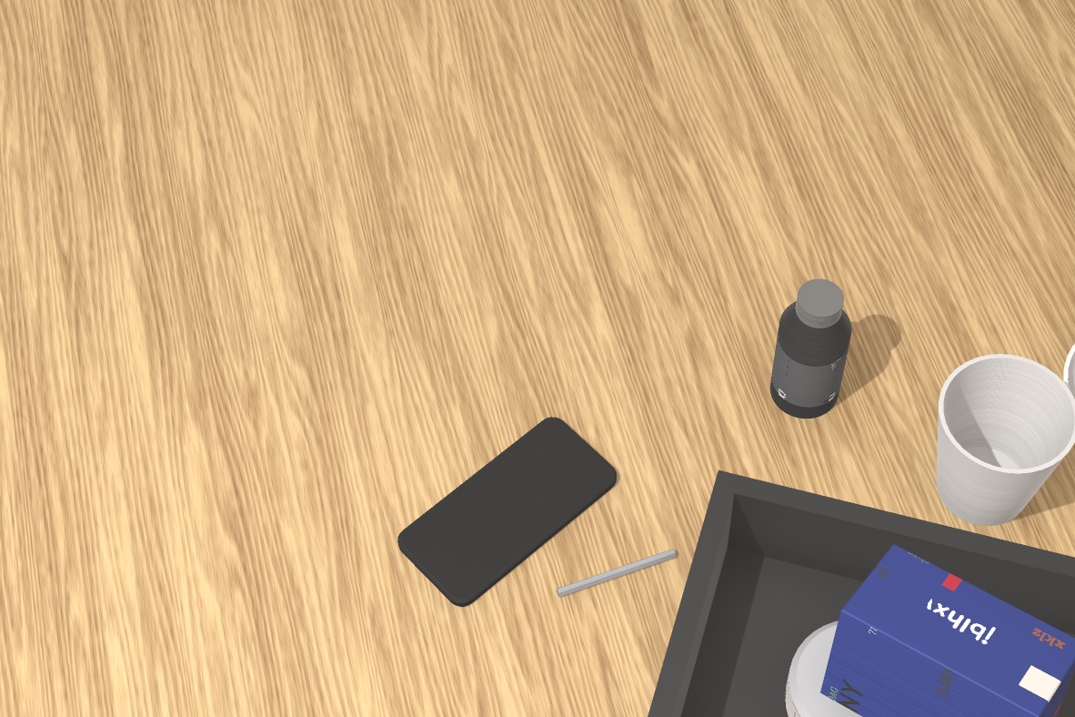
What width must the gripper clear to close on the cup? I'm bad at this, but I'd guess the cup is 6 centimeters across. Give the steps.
Distance: about 109.5 cm
Edge pixels: (938, 438), (1074, 442)
Size in the image = sqrt((1074 - 938)^2 + (442 - 438)^2) = 136 px
Focal length: about 1760 px
Actual size = distance * size in the image / focal length = 109.5 * 136 / 1760 = 8.5 cm
